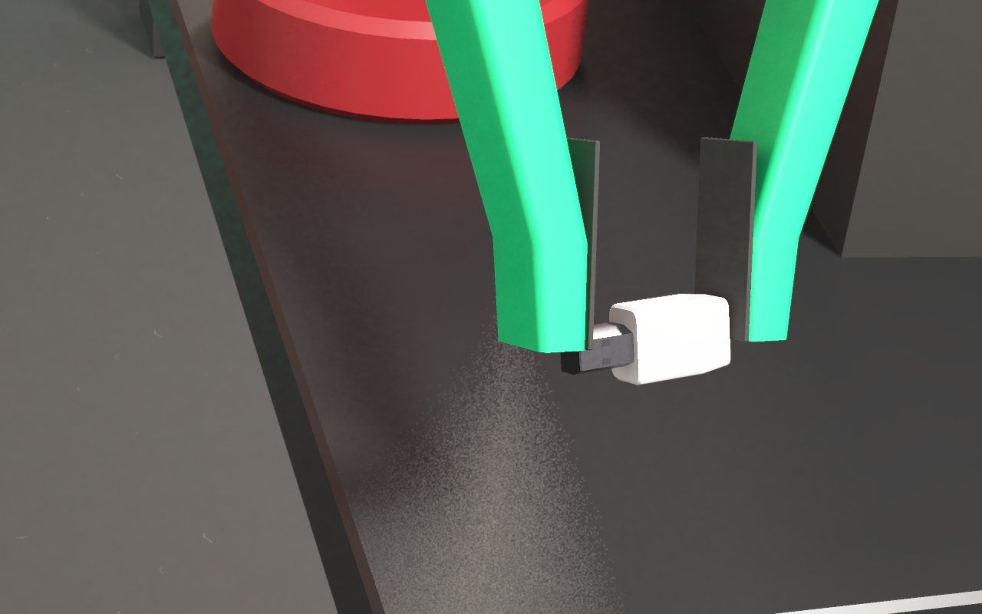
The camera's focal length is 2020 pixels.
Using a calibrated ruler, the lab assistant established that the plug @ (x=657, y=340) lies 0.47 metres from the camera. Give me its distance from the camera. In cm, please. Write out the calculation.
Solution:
Depth = 47.0 cm, as given
No estimate is needed, so the answer is 47.0 cm.
